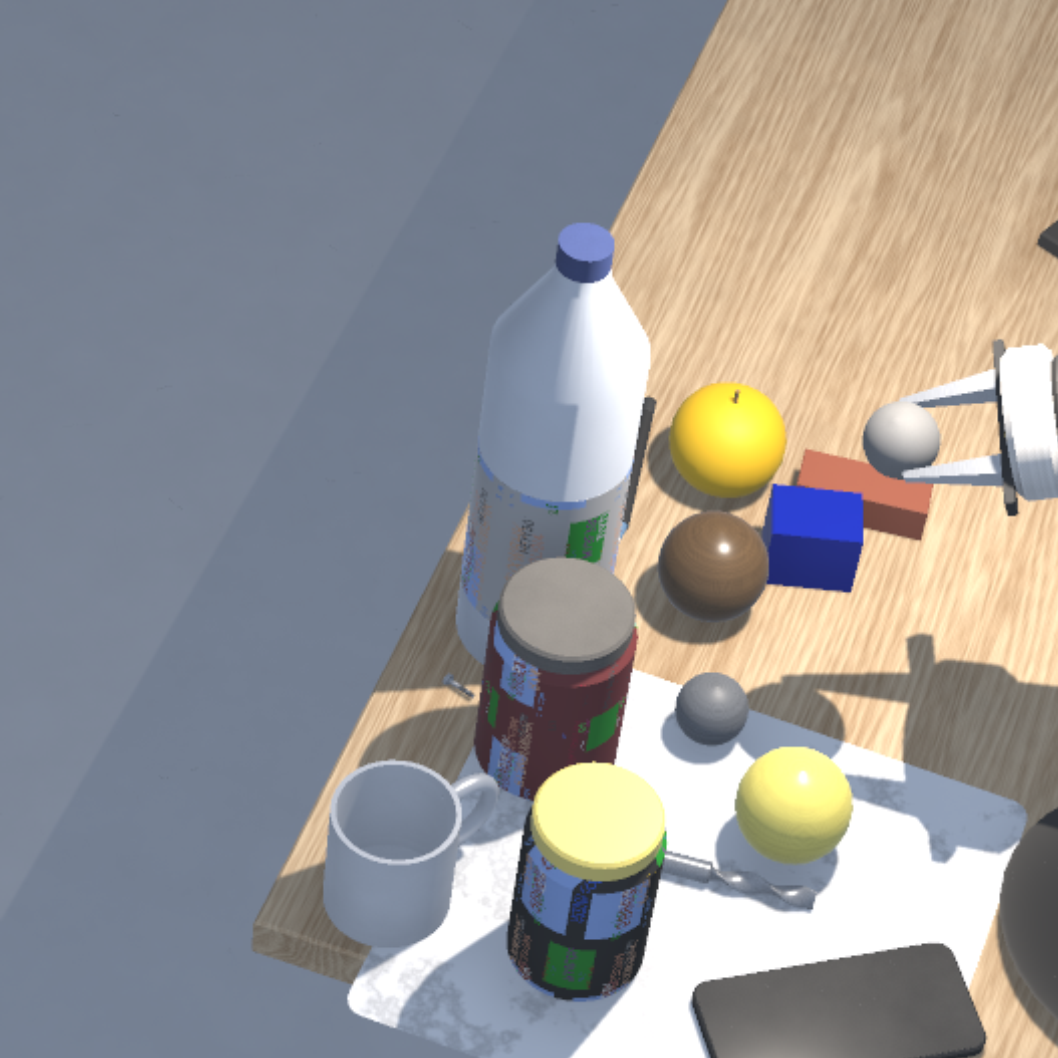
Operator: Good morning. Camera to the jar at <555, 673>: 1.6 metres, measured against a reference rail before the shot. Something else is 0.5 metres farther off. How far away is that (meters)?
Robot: 2.1 metres
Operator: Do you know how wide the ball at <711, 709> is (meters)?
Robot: 0.04 metres
